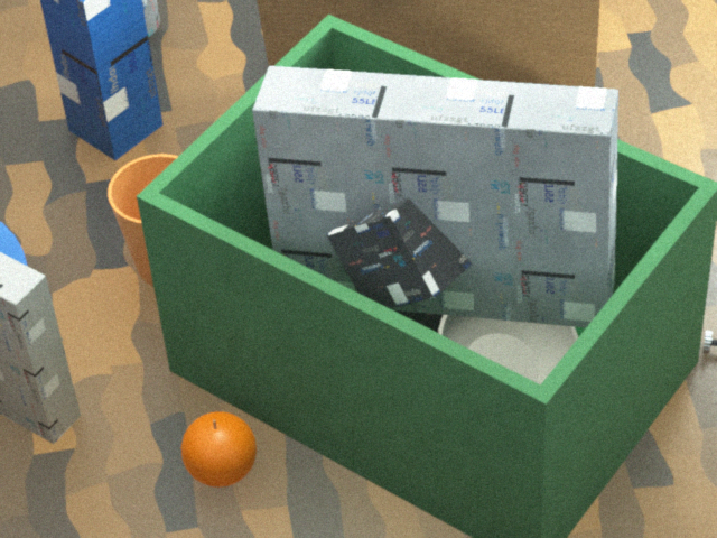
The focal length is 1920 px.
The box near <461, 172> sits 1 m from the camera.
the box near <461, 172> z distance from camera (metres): 1
